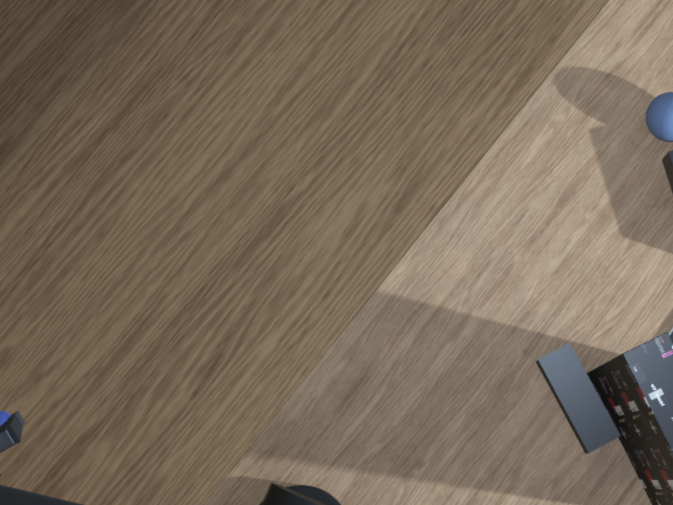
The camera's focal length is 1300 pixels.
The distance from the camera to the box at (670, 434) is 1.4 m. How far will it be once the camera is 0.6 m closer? Going by the figure you gave, it's 0.8 m.
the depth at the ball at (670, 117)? That's 1.68 m.
